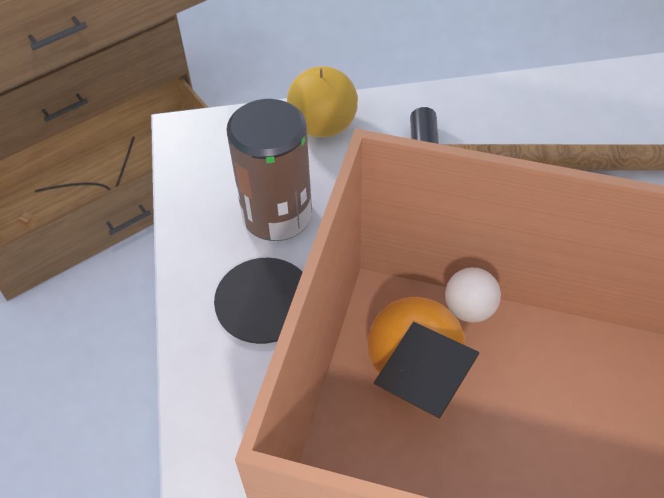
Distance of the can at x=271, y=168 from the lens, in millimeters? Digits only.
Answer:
652
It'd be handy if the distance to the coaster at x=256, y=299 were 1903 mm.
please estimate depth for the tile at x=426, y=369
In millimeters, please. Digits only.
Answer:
566
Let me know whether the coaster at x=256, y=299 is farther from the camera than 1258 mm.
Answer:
No.
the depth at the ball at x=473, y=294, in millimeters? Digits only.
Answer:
603
